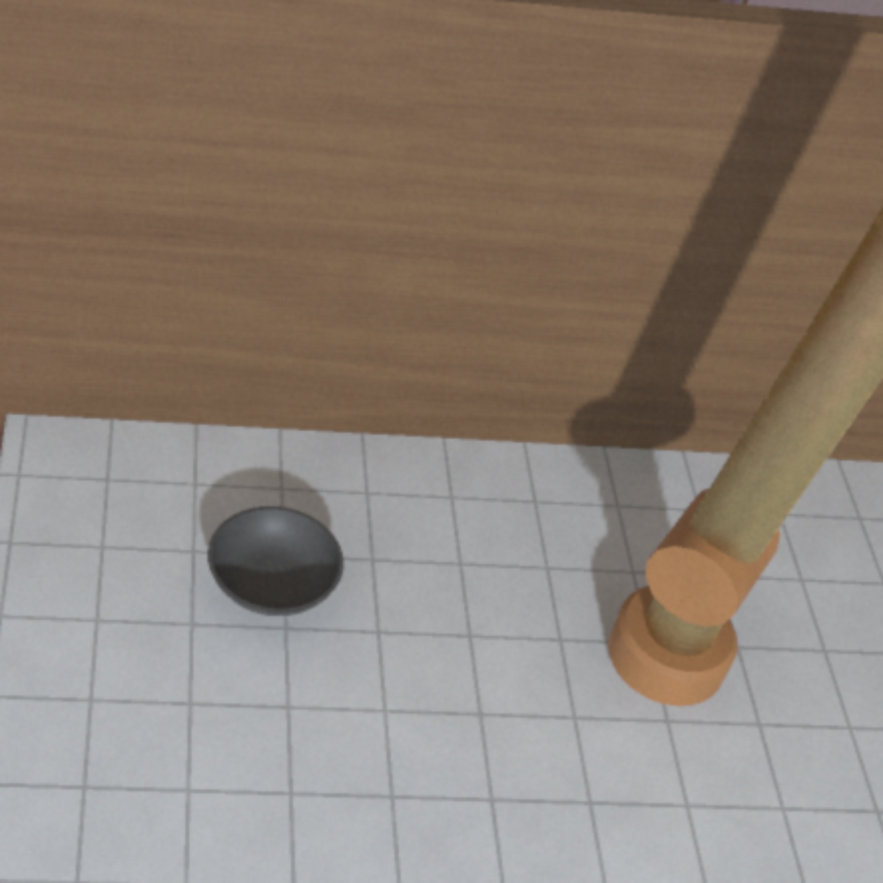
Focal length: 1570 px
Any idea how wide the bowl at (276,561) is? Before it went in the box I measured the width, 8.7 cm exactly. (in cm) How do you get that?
Actual size ≈ 8.7 cm (your figure)
There's nothing to calculate: the width is 8.7 cm.
